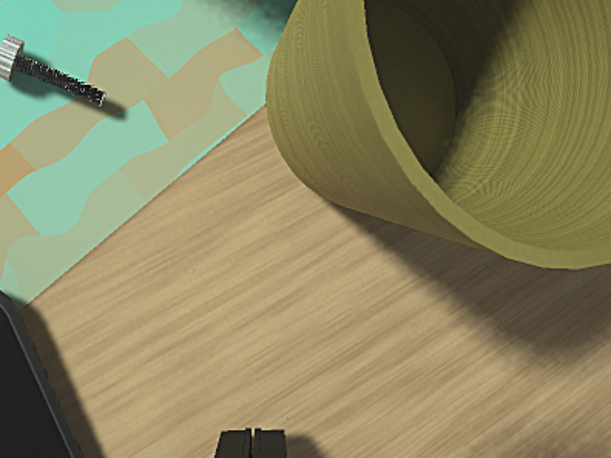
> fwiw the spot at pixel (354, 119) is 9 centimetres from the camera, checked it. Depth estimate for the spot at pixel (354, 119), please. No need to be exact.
Using the given value, 9 centimetres.
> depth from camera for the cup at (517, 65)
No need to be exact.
The camera is 15 centimetres from the cup at (517, 65).
